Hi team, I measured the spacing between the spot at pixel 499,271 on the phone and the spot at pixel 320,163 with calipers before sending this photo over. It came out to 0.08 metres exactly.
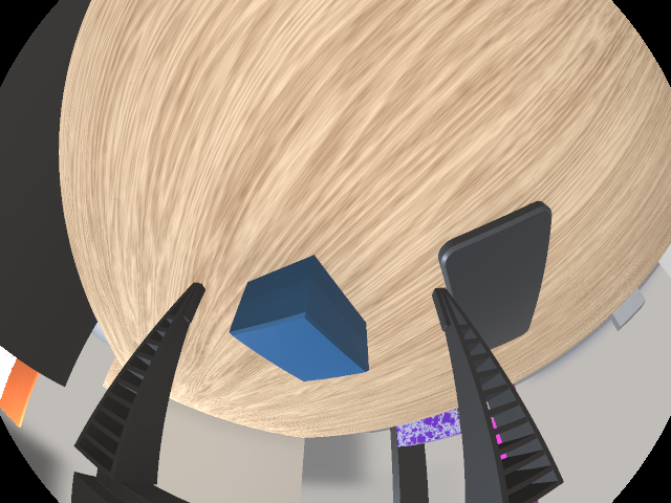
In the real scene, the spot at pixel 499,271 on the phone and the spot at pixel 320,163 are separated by 0.08 metres, point to point.
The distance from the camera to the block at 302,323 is 0.06 metres.
